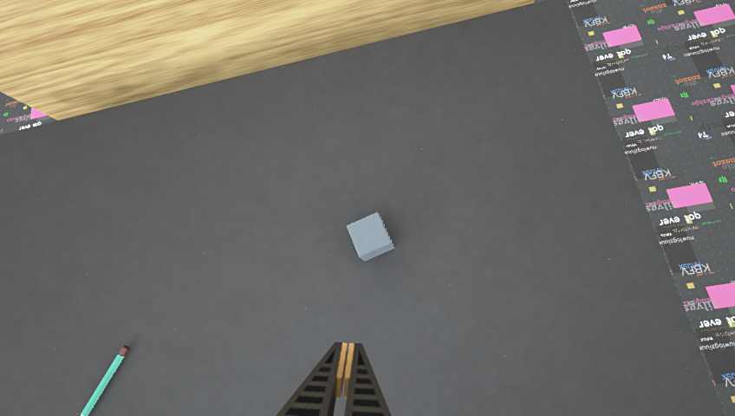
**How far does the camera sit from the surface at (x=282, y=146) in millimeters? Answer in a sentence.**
The z-distance from the camera to the surface at (x=282, y=146) is 521 mm.

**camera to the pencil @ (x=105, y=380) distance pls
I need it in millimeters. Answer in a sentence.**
The distance from the camera to the pencil @ (x=105, y=380) is 466 mm.

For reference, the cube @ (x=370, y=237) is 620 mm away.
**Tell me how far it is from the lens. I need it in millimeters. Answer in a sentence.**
Relative to the camera, the cube @ (x=370, y=237) sits at a depth of 620 mm.

